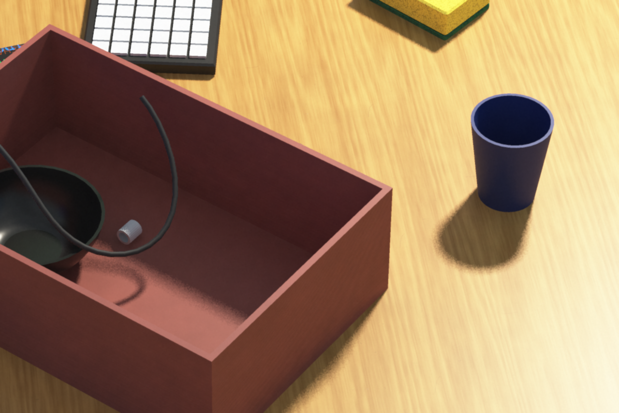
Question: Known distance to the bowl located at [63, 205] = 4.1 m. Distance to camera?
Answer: 4.1 m

